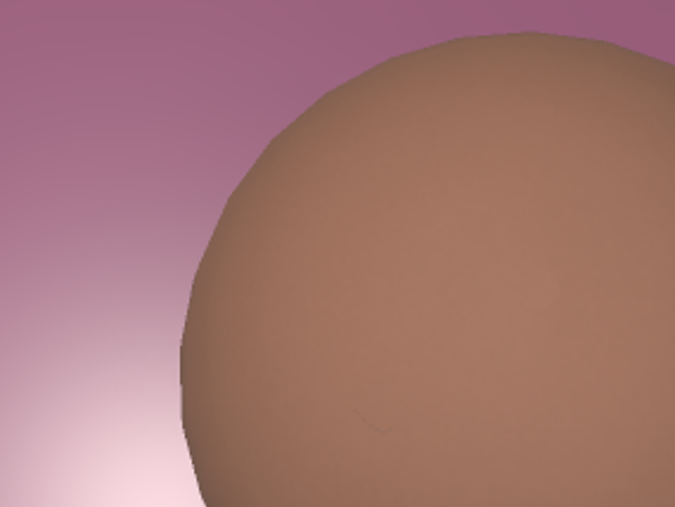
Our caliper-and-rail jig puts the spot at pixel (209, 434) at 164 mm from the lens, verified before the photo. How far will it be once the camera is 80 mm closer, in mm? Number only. 84
